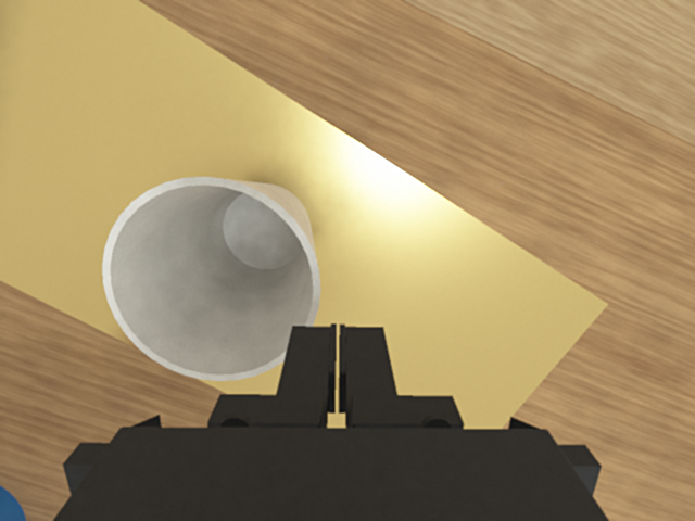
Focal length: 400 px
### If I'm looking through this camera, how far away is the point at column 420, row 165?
about 25.9 cm

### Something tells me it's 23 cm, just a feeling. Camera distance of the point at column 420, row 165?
about 25.9 cm

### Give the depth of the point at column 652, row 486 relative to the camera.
about 33.5 cm

